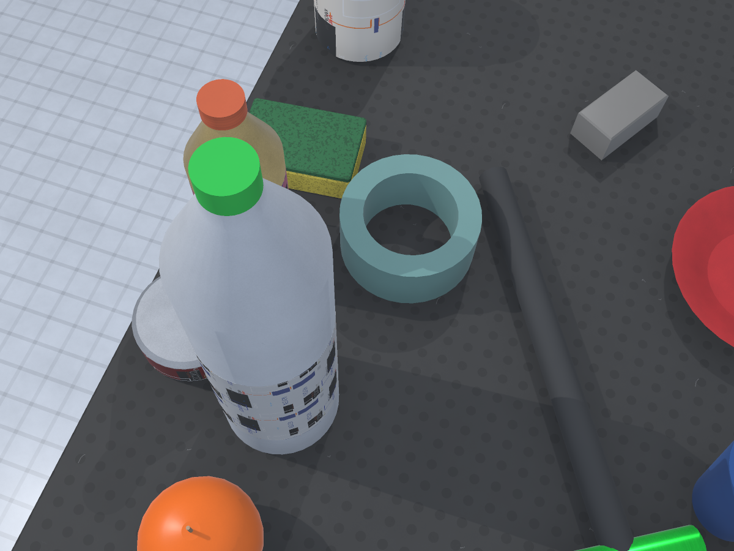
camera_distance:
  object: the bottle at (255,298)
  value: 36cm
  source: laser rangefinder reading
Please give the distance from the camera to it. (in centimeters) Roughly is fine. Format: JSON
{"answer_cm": 36}
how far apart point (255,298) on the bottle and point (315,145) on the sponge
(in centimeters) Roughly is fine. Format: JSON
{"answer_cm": 31}
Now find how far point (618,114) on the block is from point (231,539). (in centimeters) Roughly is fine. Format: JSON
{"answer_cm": 46}
